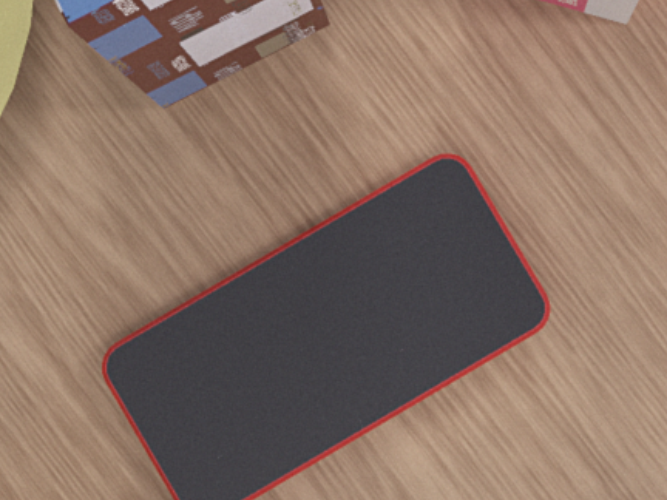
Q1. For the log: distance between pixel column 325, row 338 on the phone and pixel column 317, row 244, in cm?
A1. Approx. 3.5 cm

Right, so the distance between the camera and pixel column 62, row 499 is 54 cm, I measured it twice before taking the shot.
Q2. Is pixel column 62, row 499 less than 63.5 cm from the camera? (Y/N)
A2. Y

